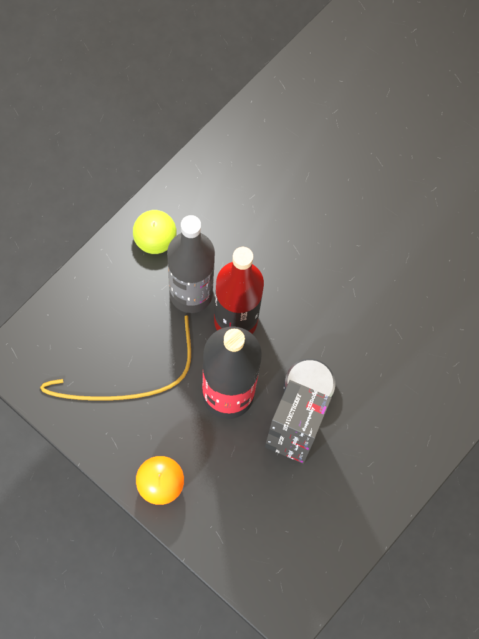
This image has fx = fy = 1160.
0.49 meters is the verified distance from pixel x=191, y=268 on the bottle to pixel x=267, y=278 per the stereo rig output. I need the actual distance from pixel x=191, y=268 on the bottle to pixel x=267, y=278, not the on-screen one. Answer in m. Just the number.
0.49
